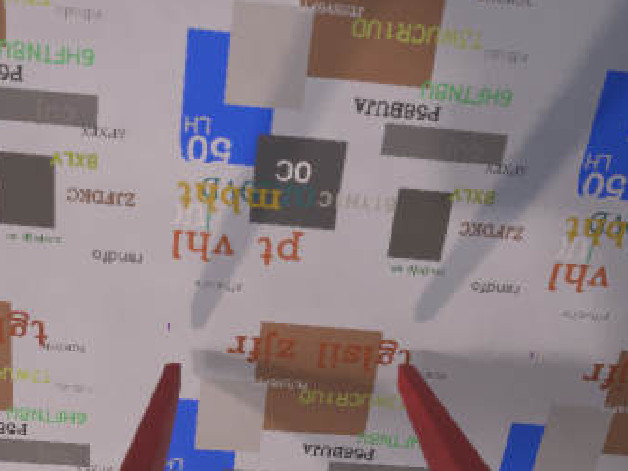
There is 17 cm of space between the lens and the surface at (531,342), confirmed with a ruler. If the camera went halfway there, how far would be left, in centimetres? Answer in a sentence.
That would be 8.5 centimetres.
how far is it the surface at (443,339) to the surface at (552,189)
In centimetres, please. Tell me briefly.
Straight line: 5.3 centimetres.
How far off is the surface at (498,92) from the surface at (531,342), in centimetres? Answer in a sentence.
I get 7.8 centimetres.
